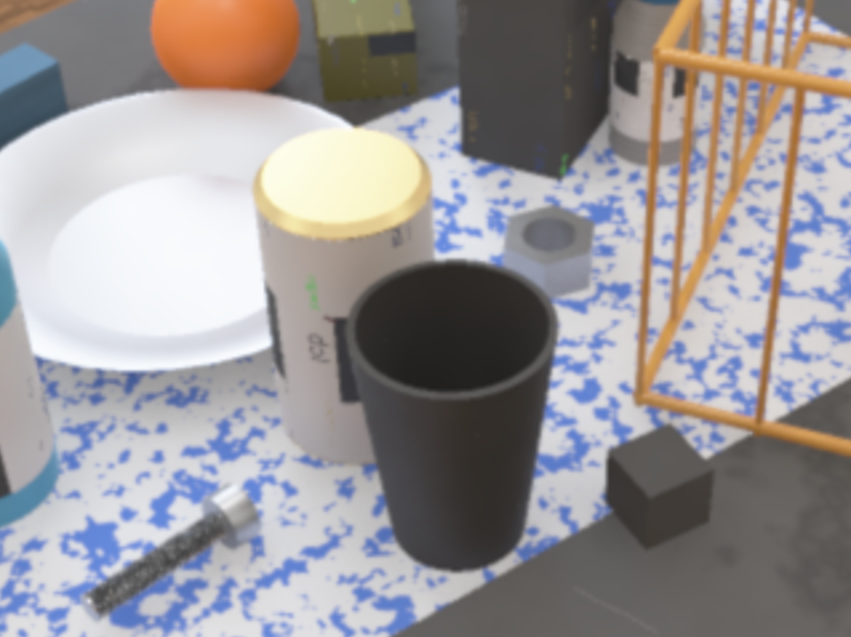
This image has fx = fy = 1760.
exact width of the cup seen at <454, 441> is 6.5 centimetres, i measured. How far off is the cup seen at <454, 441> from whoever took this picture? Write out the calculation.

True span ≈ 6.5 cm (as stated)
Edge pixels: (369, 435), (548, 392)
Apparent span = sqrt((548 - 369)^2 + (435 - 392)^2) = 184 px
Depth = focal length * true span / apparent span = 1760 * 6.5 / 184 = 62.2 cm
